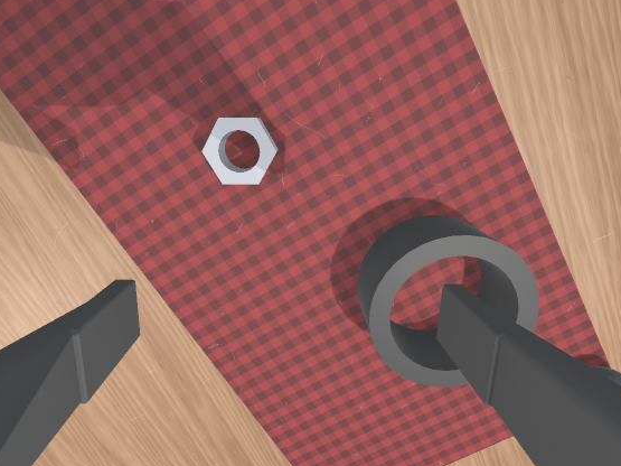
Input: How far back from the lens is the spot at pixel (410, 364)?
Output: about 234 millimeters
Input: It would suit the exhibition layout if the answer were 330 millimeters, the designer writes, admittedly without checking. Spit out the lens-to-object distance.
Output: about 234 millimeters
